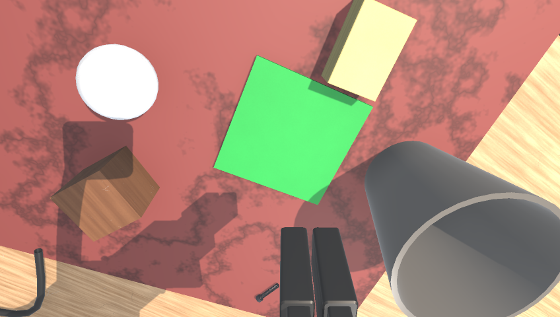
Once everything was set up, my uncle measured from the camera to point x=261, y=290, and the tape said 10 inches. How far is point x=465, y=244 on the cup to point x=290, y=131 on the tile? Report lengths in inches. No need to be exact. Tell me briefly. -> It comes to 5 inches.
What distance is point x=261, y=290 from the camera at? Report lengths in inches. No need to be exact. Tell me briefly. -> That's 10 inches.
